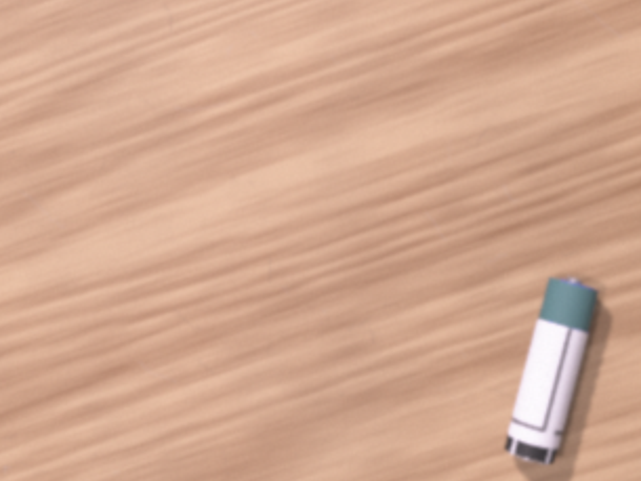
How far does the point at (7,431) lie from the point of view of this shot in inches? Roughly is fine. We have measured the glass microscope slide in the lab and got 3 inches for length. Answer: The camera is 14 inches from the point at (7,431).
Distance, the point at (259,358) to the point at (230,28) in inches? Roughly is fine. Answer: Around 4 inches.
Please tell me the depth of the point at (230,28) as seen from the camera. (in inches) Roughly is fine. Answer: That's 13 inches.
